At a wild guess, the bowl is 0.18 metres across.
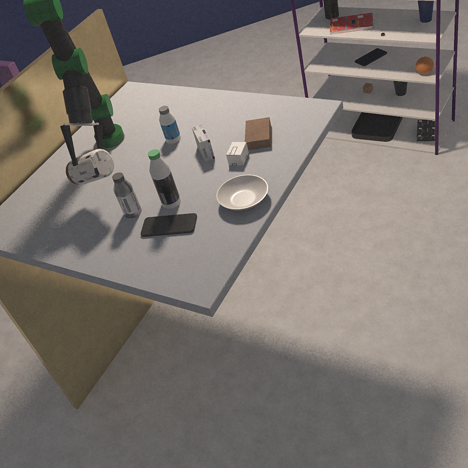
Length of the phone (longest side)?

Around 0.15 metres.

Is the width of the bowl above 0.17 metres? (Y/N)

N.

